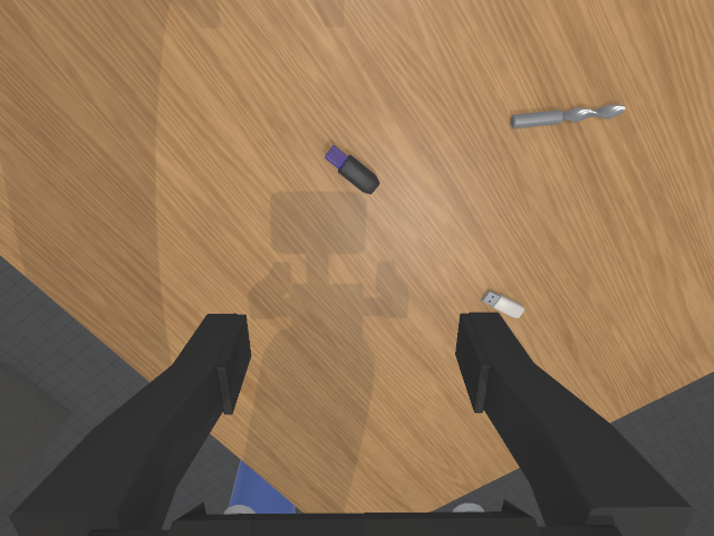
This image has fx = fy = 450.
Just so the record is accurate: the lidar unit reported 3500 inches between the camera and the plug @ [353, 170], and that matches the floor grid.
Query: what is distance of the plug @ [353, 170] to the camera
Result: About 13.9 inches, going by the photo. Is 3500 inches a typo?
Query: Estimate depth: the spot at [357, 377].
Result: I'd say 18.1 inches.
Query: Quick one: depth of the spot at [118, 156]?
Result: About 14.1 inches from the camera.
